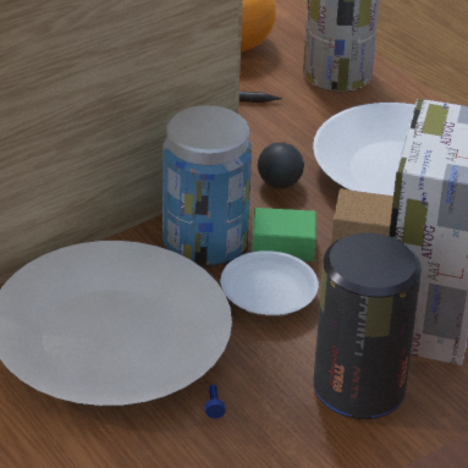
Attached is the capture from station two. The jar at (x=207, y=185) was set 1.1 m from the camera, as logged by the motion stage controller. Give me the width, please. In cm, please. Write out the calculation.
Distance = 110.0 cm (as stated)
Edge pixels: (163, 185), (249, 185)
Size in pixels = 249 - 163 = 86 px
Focal length ≈ 1470 px
Real size = distance × size in pixels / focal length = 110.0 × 86 / 1470 = 6.4 cm
